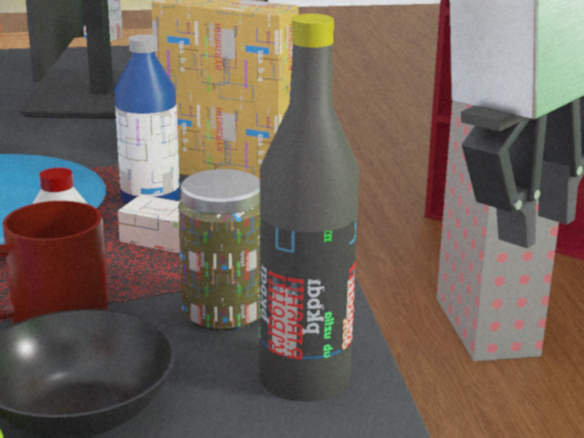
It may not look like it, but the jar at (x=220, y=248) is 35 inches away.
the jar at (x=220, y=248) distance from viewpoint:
35 inches
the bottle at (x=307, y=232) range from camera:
30.2 inches
